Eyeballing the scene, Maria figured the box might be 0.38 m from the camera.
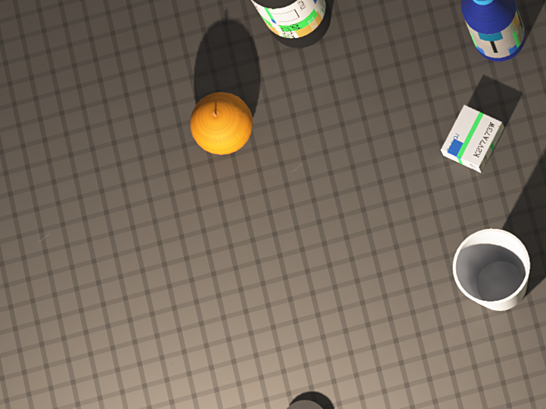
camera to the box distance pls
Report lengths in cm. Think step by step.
Physical size ≈ 5.3 cm
Edges: (452, 128), (493, 148)
Size in the image = √((493 - 452)² + (148 - 128)²) = 46 px
Focal length ≈ 2770 px
Distance from the camera = focal length · physical size / size in the image = 2770 · 5.3 / 46 = 319.2 cm
